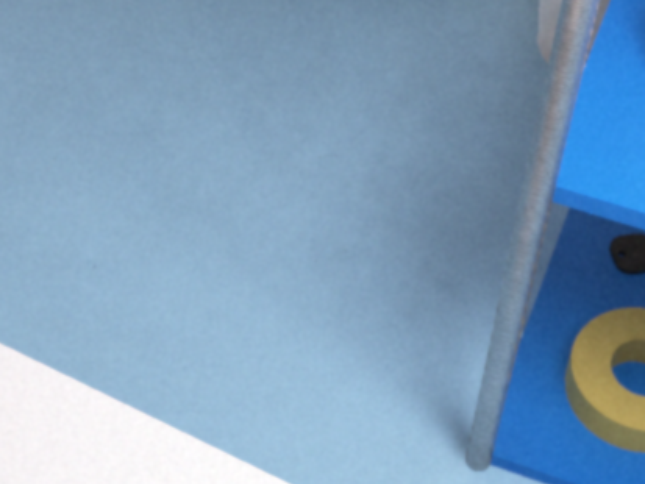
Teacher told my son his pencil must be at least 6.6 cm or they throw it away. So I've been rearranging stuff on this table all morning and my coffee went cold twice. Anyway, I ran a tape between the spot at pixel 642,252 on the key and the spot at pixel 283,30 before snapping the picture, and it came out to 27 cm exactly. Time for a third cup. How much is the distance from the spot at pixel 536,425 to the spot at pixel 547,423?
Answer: 0.6 cm
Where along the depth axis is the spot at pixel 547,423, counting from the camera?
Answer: 83.1 cm
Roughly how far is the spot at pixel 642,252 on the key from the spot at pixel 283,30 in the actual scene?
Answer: 27 cm
